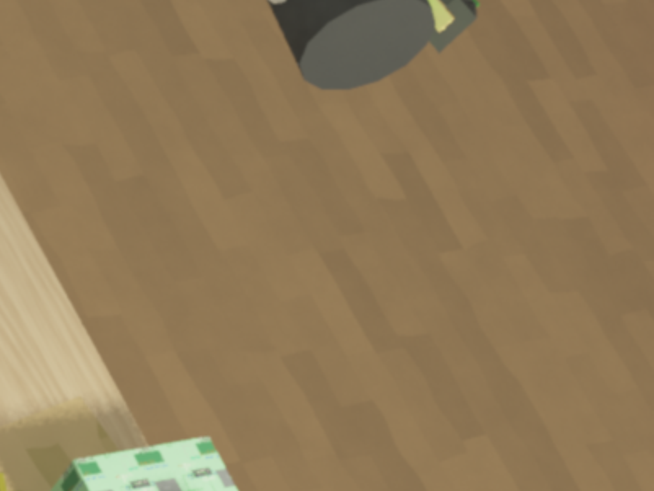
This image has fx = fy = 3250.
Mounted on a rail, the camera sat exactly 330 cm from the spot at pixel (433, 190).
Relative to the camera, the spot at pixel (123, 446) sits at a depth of 195 cm.
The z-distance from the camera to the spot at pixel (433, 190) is 330 cm.
